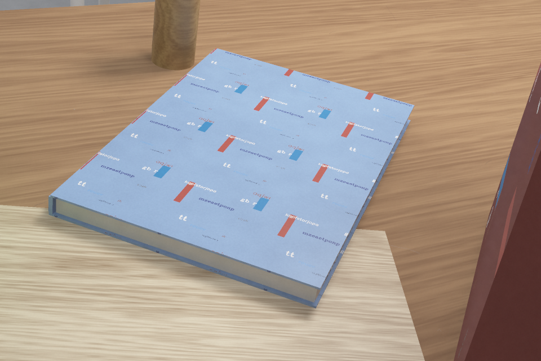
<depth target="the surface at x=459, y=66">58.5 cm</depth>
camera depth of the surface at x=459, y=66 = 58.5 cm.
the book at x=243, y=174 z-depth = 41.5 cm.
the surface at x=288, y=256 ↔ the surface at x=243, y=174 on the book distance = 6.4 cm.
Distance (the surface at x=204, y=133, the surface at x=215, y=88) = 5.1 cm.
